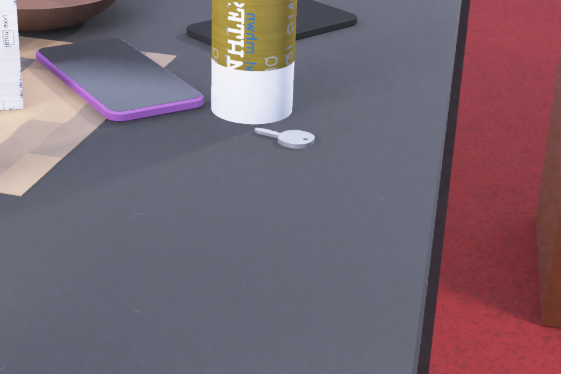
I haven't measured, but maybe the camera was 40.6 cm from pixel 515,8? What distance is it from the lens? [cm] 408.9 cm
